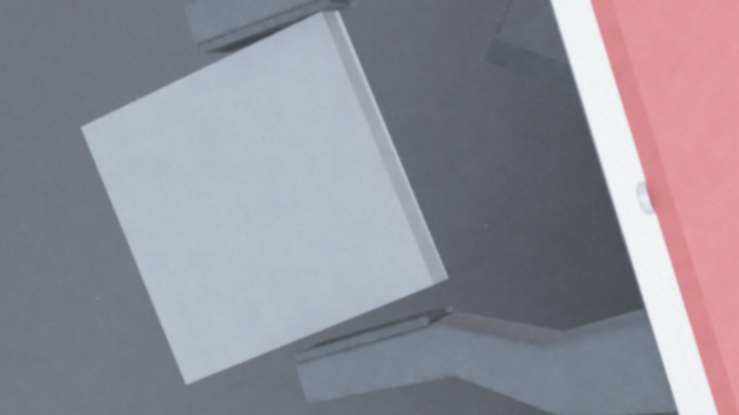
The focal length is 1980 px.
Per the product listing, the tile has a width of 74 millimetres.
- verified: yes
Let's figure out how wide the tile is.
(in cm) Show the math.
Physical span ≈ 7.4 cm (given)
No estimate is needed, so the answer is 7.4 cm.
